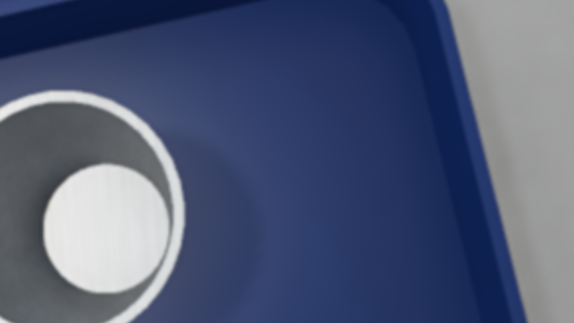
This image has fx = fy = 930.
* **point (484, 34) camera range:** 405 mm
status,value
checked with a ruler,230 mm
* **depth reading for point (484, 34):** 230 mm
